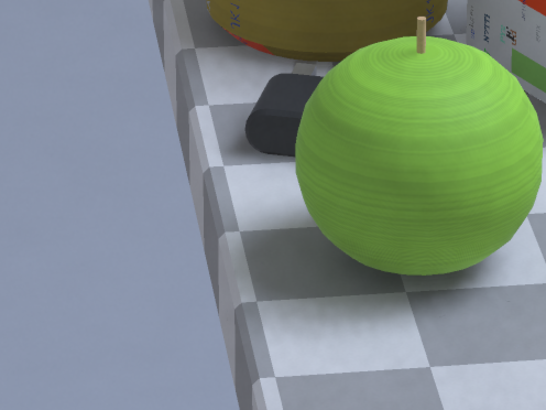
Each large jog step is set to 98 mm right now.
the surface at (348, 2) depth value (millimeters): 1112
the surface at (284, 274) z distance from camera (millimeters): 1003
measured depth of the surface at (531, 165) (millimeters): 980
